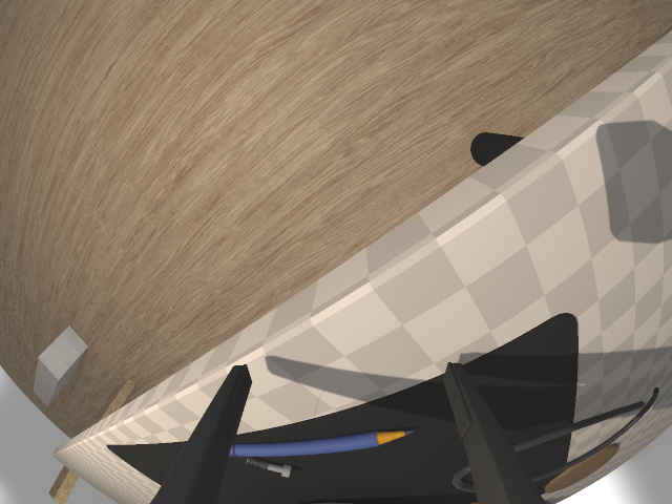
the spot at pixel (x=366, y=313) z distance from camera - 8.9 cm
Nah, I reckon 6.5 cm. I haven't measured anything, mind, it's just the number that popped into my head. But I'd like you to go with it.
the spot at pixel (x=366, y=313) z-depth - 8.9 cm
